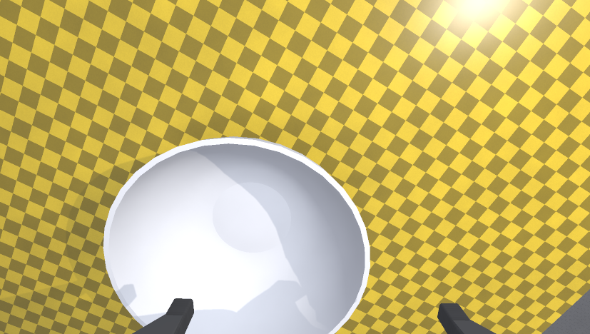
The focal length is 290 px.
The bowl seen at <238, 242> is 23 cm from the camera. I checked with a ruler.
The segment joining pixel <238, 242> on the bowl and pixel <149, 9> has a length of 17.4 cm.
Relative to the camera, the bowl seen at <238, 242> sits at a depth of 23 cm.
